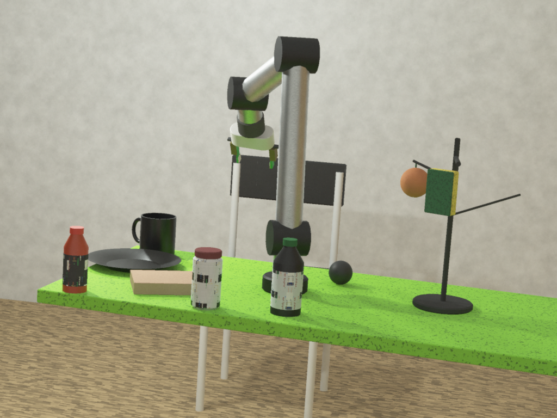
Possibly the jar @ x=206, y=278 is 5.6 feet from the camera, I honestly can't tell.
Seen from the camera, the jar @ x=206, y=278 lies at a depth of 8.1 feet.
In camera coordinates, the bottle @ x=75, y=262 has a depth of 8.3 feet.
